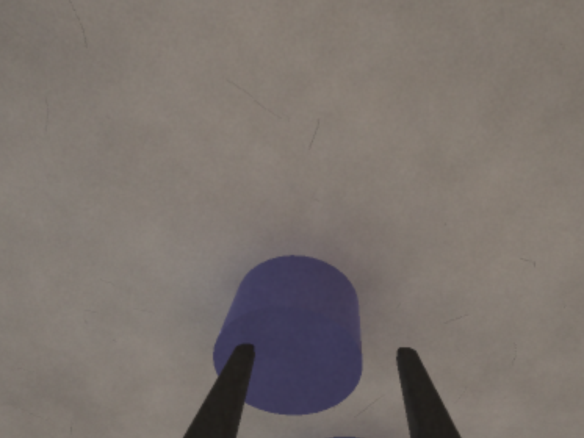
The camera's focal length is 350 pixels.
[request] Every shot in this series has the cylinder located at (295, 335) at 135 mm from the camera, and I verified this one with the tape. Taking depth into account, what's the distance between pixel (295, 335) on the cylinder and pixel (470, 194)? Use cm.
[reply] 8.7 cm
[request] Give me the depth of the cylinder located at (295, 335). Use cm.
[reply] 13.5 cm
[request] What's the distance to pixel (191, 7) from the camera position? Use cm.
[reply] 11.8 cm
